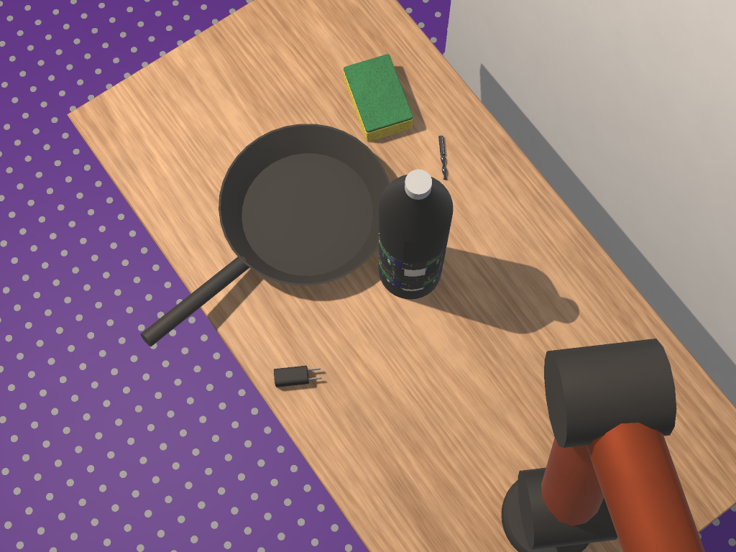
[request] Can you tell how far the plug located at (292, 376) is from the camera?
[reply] I'd estimate 4.6 feet.
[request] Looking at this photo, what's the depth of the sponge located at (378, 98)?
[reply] I'd say 4.9 feet.
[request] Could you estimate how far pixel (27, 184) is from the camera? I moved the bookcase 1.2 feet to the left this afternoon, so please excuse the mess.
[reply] Somewhere near 8 feet.
